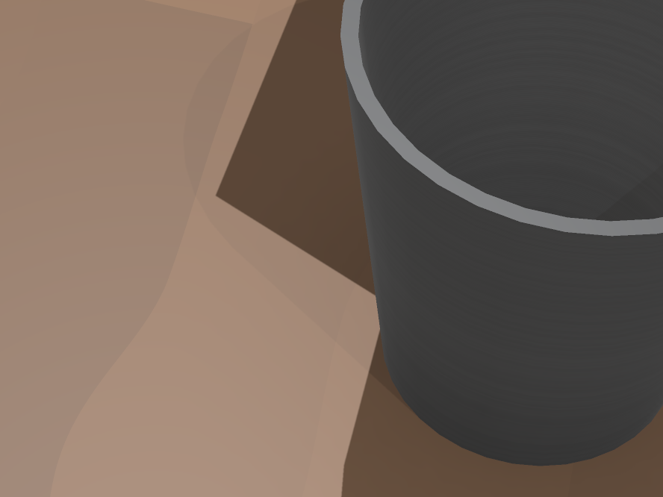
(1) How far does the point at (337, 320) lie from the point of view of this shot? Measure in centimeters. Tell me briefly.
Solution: Roughly 44.8cm from the viewpoint.
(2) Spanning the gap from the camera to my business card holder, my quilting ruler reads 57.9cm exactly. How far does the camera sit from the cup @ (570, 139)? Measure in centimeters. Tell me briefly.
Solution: Estimated at 44.4cm.
